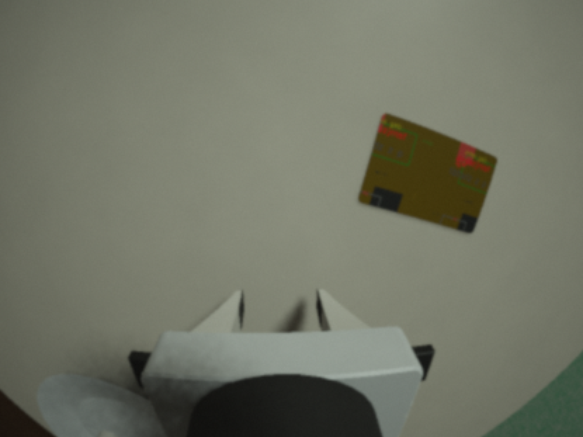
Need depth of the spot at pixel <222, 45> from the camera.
Roughly 155 mm.

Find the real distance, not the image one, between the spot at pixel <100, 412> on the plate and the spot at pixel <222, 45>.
~325 mm

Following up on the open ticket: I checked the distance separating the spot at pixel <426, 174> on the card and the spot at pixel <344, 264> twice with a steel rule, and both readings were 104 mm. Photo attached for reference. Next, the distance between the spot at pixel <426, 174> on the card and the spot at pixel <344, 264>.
Using the given value, 104 mm.

